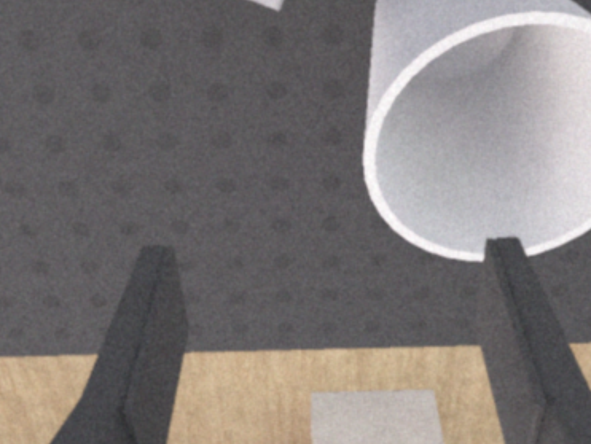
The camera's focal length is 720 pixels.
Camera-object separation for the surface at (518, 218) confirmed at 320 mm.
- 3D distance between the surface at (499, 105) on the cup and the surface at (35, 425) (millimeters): 2600
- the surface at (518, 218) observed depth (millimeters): 320
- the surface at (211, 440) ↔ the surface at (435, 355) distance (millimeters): 906
